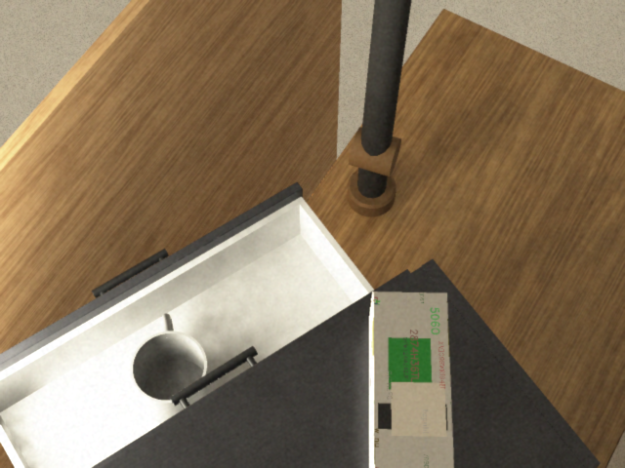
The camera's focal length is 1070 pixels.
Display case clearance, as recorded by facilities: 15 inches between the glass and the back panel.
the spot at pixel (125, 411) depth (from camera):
50 inches
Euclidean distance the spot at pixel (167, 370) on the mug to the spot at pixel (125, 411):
3 inches
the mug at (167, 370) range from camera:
51 inches
